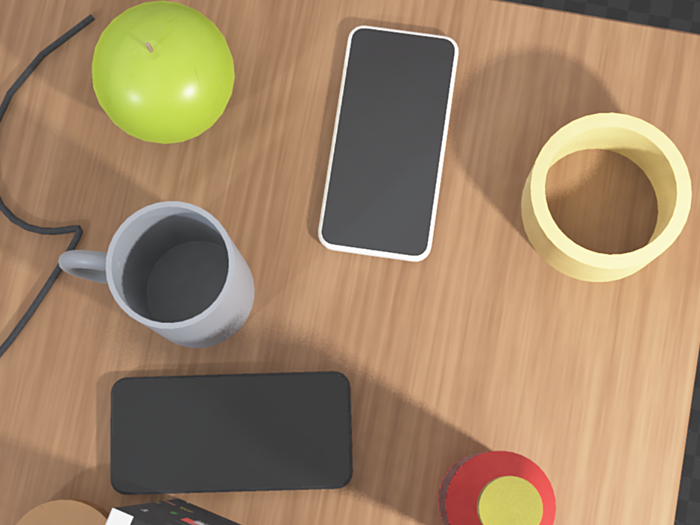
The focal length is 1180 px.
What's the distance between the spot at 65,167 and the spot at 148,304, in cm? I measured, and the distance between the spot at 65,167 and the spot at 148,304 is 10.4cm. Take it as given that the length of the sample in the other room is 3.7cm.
10.4 cm
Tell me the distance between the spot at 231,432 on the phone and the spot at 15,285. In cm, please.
16.4 cm
